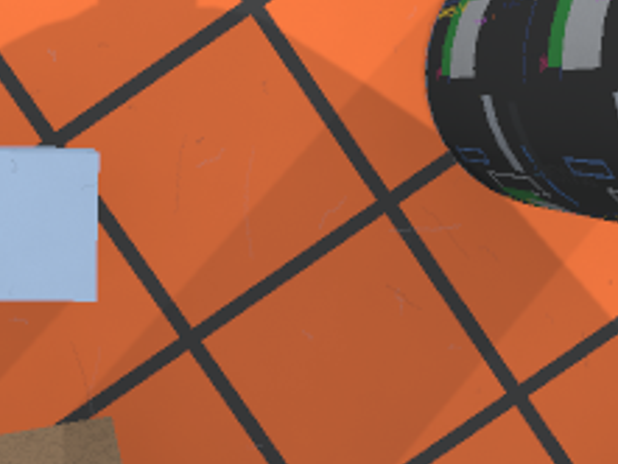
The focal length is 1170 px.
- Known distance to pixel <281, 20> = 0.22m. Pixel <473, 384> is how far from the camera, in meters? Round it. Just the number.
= 0.24
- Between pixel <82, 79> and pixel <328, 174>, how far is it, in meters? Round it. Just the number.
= 0.05
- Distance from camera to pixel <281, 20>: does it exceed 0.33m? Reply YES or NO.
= NO
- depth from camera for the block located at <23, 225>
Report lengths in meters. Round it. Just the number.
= 0.19
